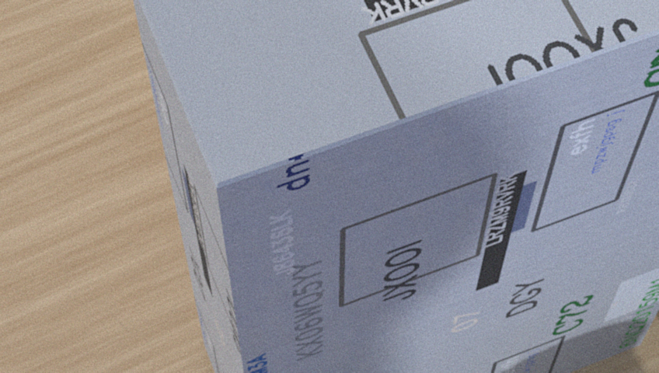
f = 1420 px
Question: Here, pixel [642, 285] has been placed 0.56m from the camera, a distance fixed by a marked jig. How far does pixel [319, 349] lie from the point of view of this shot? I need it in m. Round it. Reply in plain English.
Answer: That's 0.48m.

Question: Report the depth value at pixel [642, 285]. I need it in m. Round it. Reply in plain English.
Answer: The camera is 0.56m from pixel [642, 285].

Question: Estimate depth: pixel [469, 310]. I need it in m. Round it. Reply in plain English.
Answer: It's 0.51m away.

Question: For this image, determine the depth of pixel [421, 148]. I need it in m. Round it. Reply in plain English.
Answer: Depth: 0.38m.

